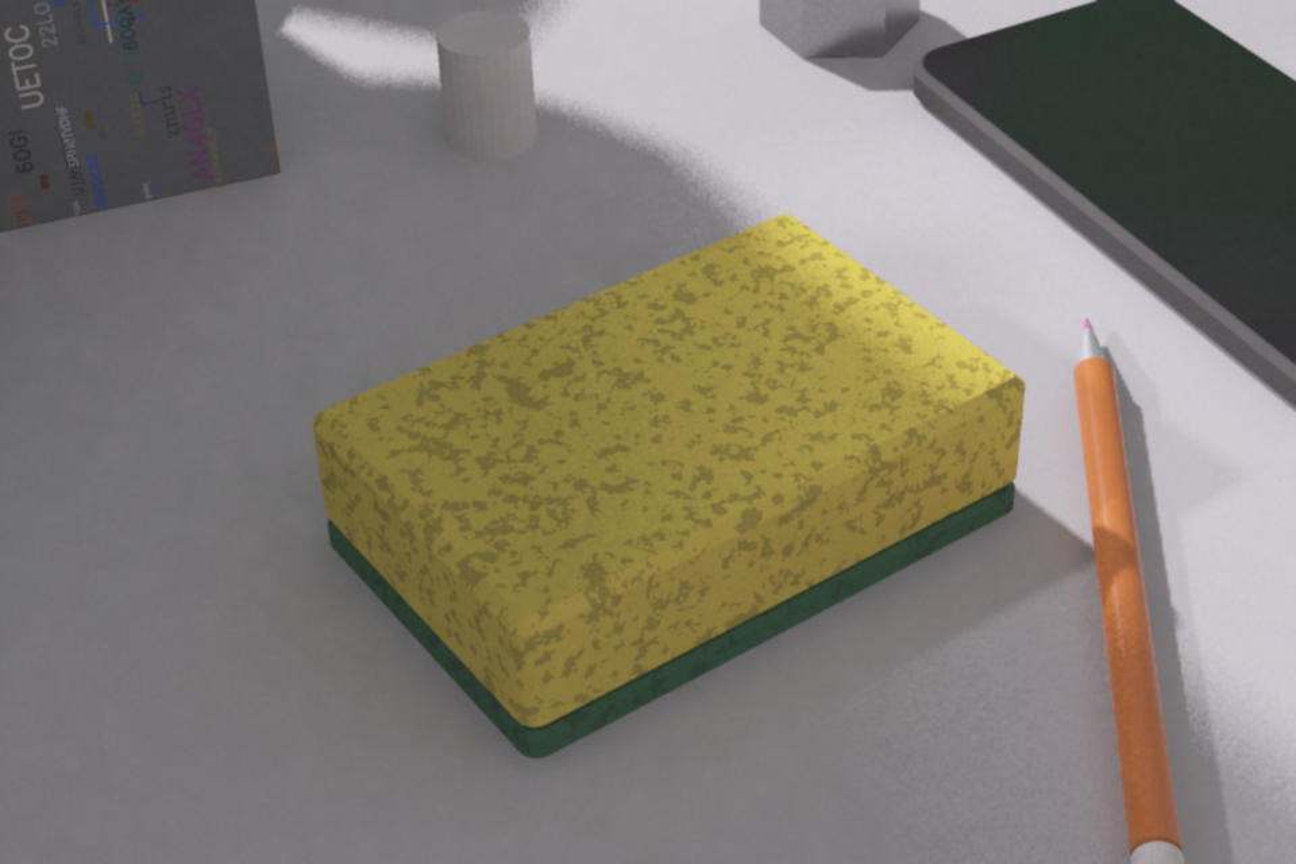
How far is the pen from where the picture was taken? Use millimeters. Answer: 362 mm
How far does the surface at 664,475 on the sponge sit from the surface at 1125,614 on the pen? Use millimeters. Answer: 77 mm
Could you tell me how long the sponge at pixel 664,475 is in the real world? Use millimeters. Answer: 104 mm
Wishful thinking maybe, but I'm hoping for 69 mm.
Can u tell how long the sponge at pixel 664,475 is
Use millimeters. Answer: 104 mm
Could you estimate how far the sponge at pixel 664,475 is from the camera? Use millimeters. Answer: 357 mm
